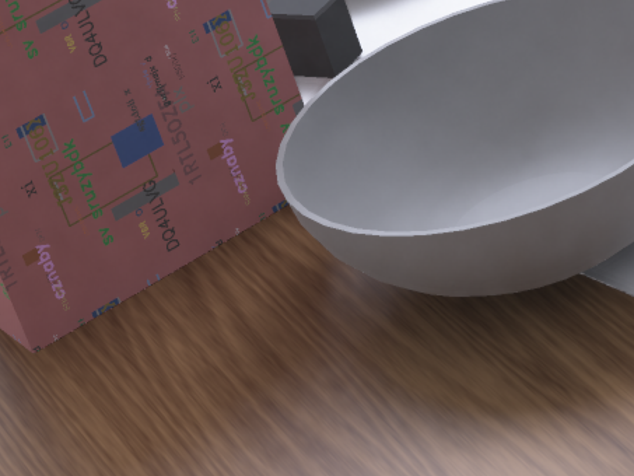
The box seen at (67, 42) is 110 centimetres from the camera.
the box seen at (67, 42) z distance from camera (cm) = 110
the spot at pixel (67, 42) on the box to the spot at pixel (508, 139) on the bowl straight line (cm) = 14
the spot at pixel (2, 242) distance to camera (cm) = 111
